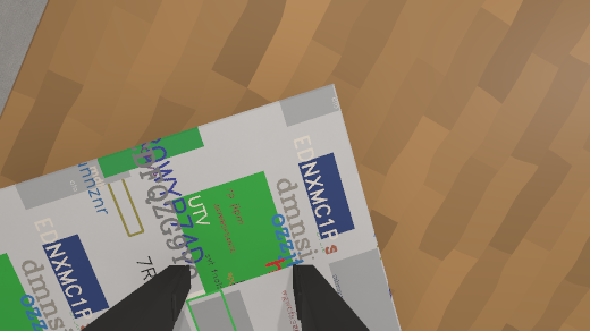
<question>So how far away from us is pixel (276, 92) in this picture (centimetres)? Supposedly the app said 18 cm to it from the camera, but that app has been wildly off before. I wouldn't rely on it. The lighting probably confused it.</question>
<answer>16.9 cm</answer>
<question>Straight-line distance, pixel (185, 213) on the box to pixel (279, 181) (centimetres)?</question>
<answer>4 cm</answer>
